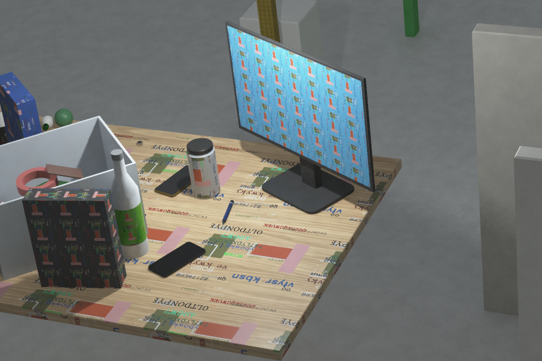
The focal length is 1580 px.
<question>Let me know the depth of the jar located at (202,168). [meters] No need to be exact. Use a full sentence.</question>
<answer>The depth of the jar located at (202,168) is 4.3 meters.</answer>
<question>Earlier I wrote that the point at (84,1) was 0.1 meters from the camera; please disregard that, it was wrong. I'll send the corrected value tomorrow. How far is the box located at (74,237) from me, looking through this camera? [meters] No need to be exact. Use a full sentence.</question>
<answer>The range from the camera to the box located at (74,237) is 3.9 meters.</answer>
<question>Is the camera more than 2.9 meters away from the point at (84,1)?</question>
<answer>yes</answer>
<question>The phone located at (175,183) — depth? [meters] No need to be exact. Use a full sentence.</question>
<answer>Along the camera's viewing axis, the phone located at (175,183) is 4.4 meters out.</answer>
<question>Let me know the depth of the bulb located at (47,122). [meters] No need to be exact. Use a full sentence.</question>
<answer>The distance between the lens and the bulb located at (47,122) is 4.7 meters.</answer>
